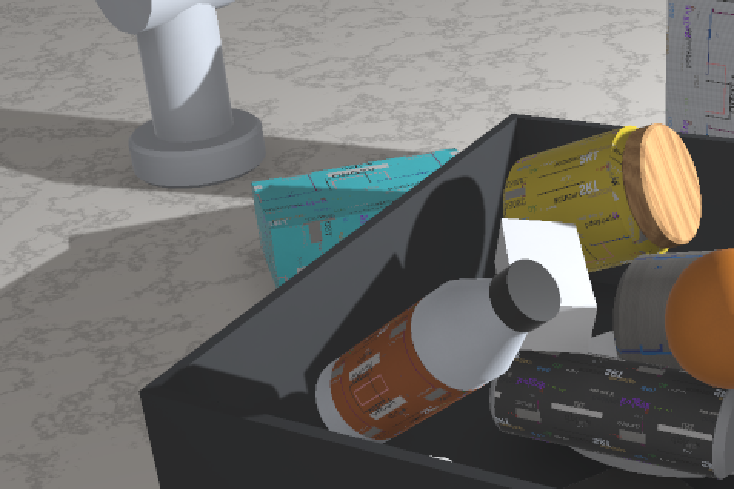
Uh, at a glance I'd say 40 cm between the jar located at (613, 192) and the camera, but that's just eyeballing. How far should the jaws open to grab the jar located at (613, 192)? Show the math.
Depth ≈ 79.6 cm
Endpoints: (542, 221), (696, 173)
Size in the image = √((696 − 542)² + (221 − 173)²) = 161 px
Focal length ≈ 1310 px
Physical size = depth × size in the image ÷ focal length = 79.6 × 161 ÷ 1310 = 9.8 cm
